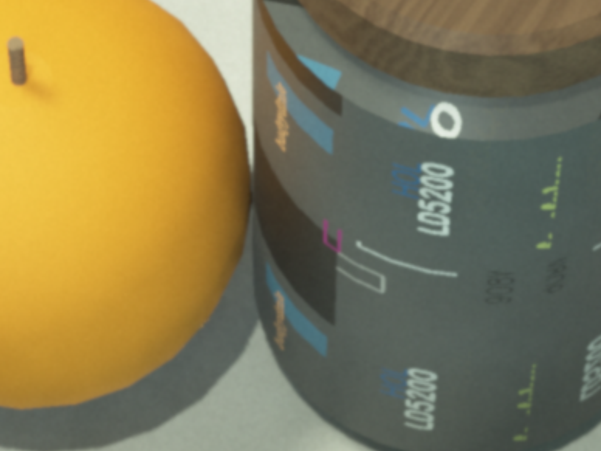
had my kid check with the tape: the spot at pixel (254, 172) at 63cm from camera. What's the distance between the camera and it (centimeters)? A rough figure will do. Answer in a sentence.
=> That's given as 63cm.
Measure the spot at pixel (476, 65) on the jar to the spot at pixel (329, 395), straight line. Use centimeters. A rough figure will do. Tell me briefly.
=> 11cm
